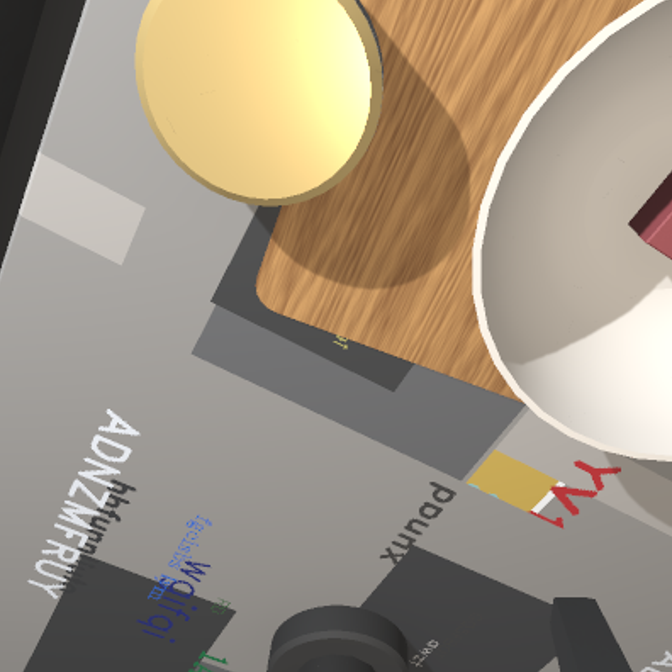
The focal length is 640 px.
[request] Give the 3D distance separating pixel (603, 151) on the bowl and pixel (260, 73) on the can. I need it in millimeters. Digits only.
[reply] 137
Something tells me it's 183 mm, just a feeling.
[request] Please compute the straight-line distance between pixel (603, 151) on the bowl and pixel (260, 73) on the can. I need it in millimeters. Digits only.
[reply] 137
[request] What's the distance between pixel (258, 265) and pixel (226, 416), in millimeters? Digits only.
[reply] 87
